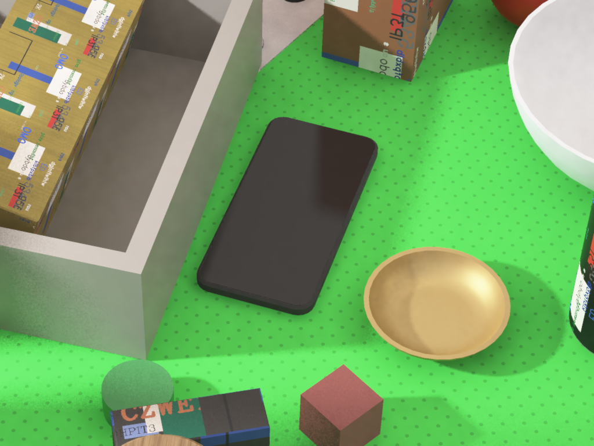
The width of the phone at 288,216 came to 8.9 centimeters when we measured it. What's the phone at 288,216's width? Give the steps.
Physical size = 8.9 cm (as stated)
Answer: 8.9 cm
